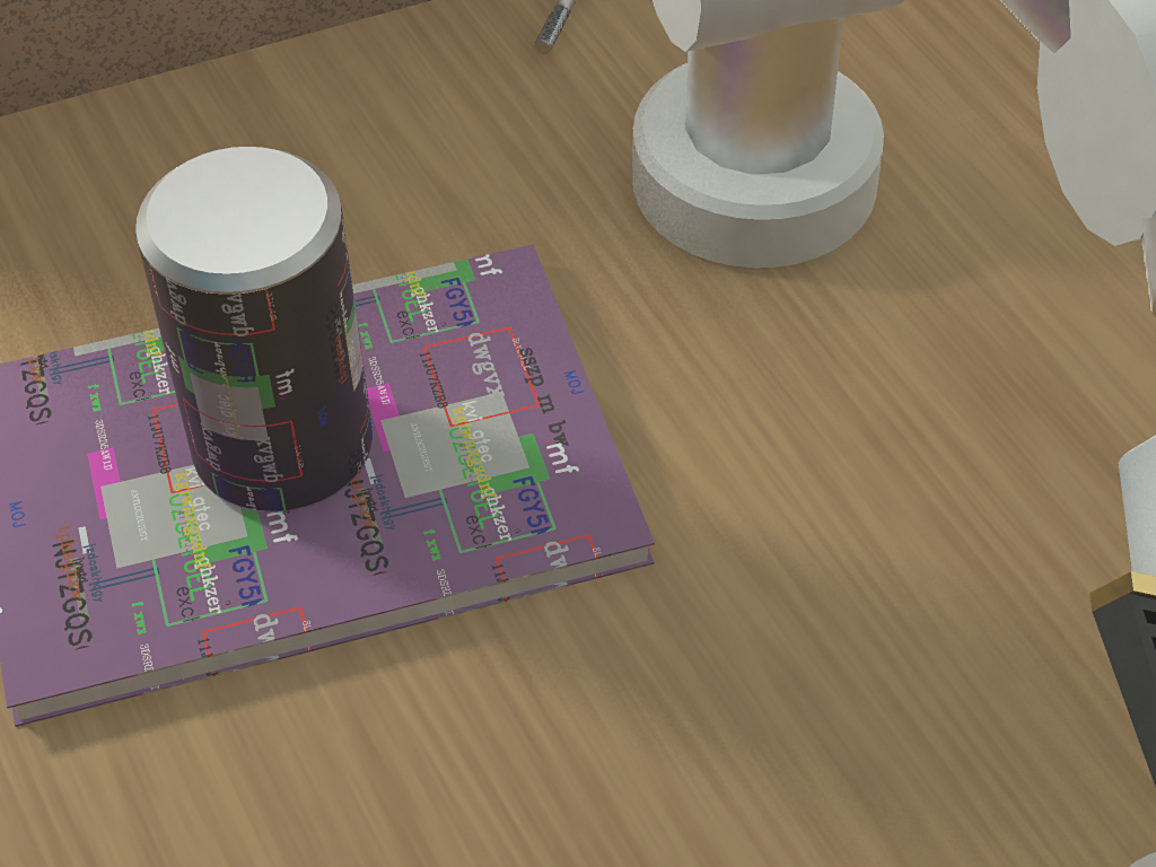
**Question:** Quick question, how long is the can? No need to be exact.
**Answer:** Maybe 0.13 m.

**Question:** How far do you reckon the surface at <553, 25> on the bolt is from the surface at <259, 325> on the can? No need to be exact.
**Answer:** Around 0.31 m.

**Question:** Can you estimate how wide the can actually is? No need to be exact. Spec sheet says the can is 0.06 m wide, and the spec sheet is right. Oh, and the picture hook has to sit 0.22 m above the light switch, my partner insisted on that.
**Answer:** 0.06 m, as you mentioned.

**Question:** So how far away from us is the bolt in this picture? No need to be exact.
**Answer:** That's 0.85 m.

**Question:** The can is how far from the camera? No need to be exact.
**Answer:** 0.61 m from the camera.

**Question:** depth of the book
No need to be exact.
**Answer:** 0.67 m from the camera.

